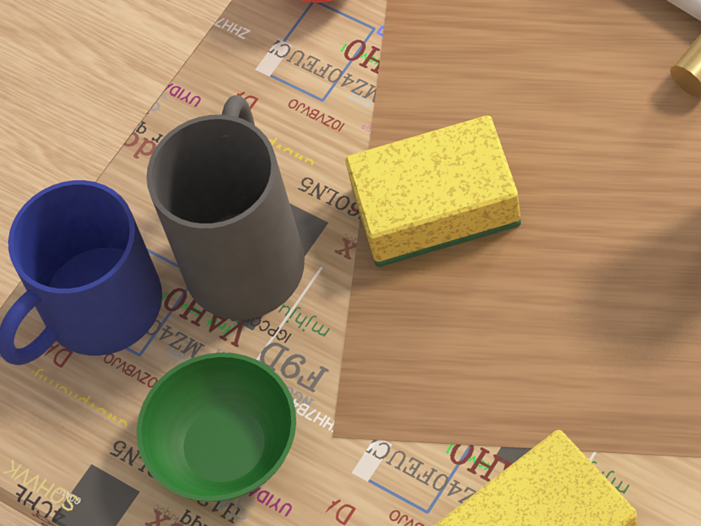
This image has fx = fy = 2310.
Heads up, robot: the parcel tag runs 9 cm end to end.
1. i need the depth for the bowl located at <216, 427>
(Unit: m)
1.37 metres.
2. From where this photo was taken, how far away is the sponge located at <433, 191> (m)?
1.38 metres.
